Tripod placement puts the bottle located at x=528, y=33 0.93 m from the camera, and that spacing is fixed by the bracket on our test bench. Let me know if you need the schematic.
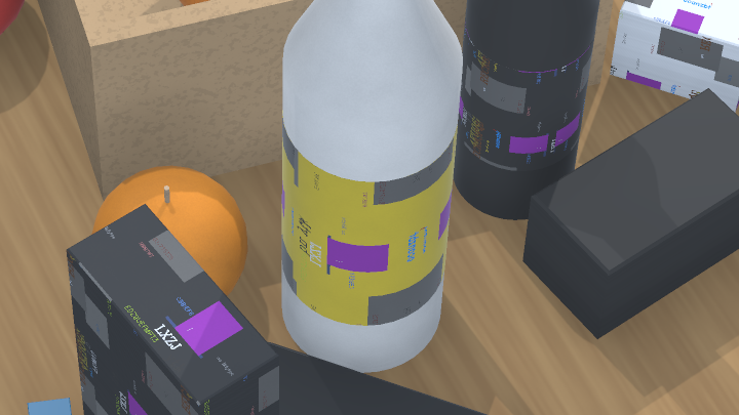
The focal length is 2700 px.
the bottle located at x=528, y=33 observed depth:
0.93 m
